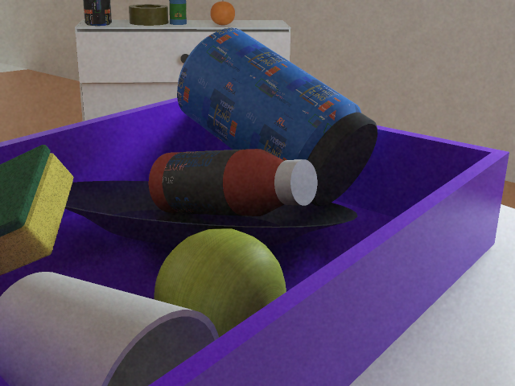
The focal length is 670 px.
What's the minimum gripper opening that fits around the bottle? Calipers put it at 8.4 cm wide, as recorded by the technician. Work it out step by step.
Physical size = 8.4 cm (as stated)
Answer: 8.4 cm
